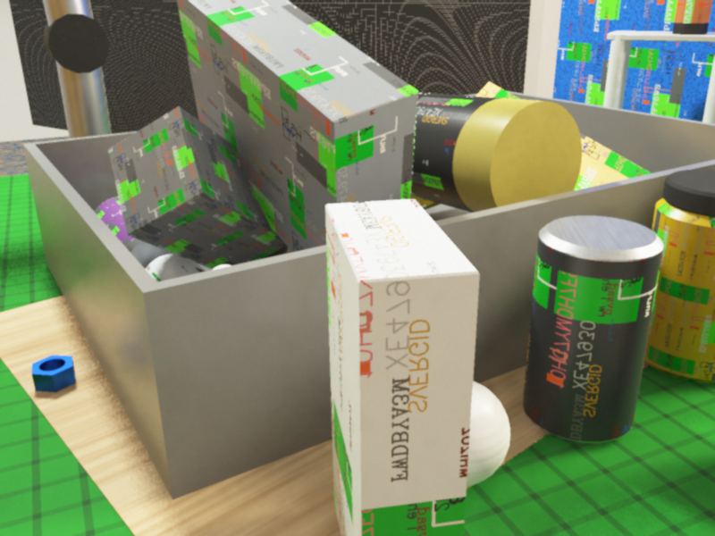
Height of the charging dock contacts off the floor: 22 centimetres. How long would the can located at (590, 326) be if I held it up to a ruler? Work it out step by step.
Depth ≈ 39.4 cm
Edge pixels: (580, 443), (603, 216)
Size in the image = √((603 - 580)² + (443 - 216)²) = 228 px
Focal length ≈ 680 px
Real size = depth × size in the image / focal length = 39.4 × 228 / 680 = 13.2 cm
